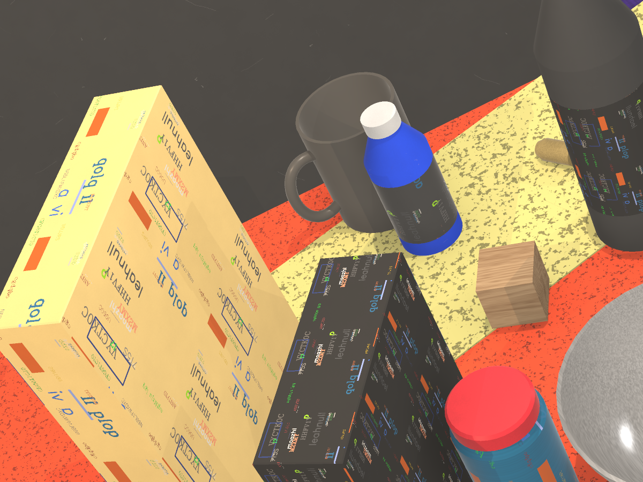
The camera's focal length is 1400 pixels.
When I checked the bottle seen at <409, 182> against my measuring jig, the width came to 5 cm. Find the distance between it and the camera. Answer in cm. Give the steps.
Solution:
Real span = 5.0 cm (your figure)
Edge pixels: (376, 192), (436, 164)
Apparent span = √((436 - 376)² + (192 - 164)²) = 66 px
Depth = focal length × real span / apparent span = 1400 × 5.0 / 66 = 106.1 cm
